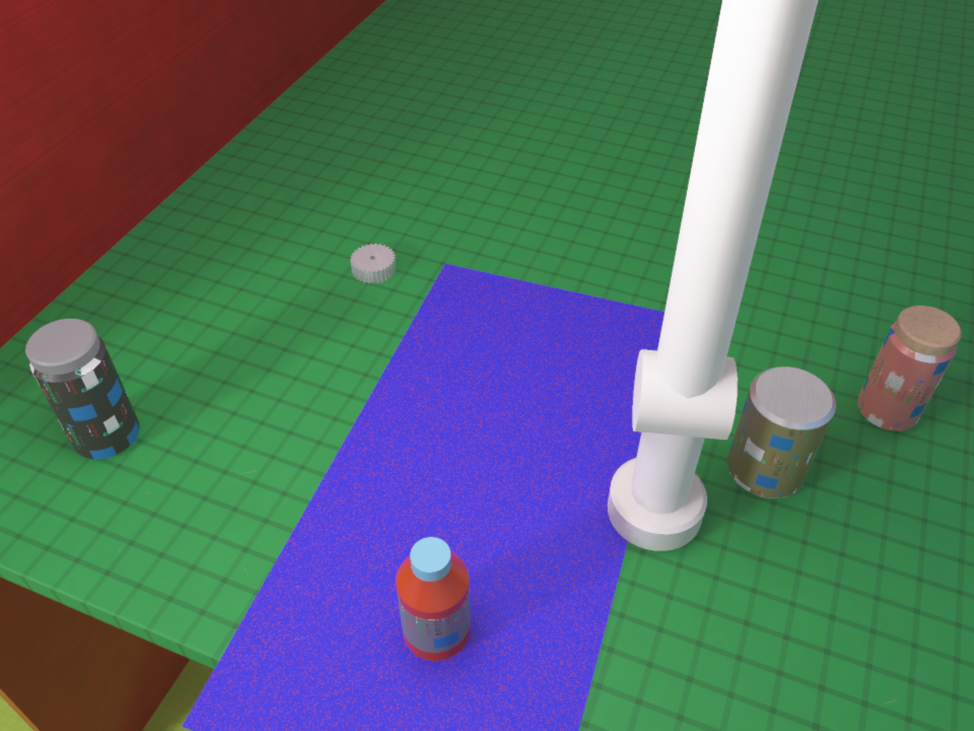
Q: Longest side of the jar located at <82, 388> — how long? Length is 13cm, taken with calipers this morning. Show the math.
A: Real span = 13.0 cm (given)
Answer: 13.0 cm
